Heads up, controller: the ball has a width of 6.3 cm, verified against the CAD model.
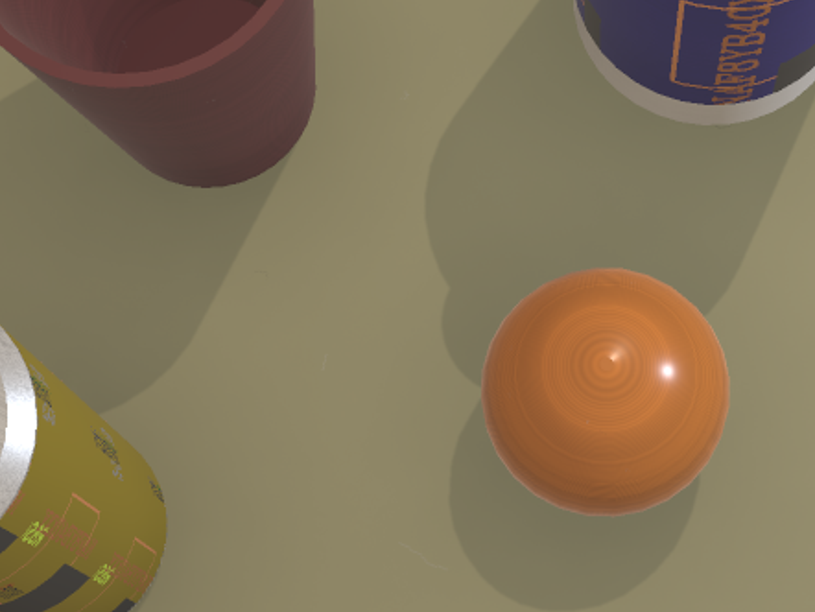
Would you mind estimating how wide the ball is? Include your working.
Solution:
Real size ≈ 6.3 cm (as stated)
There's nothing to calculate: the width is 6.3 cm.
